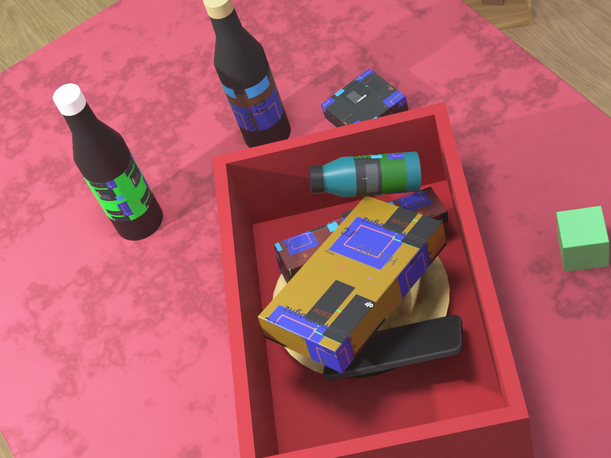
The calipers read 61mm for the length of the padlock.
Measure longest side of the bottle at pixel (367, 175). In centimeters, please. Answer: Roughly 11.5cm.
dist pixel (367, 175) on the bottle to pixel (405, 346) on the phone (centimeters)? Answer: Roughly 18.1cm.
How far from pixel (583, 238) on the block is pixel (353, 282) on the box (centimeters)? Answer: Roughly 25.1cm.
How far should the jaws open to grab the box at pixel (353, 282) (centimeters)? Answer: Roughly 10.2cm.
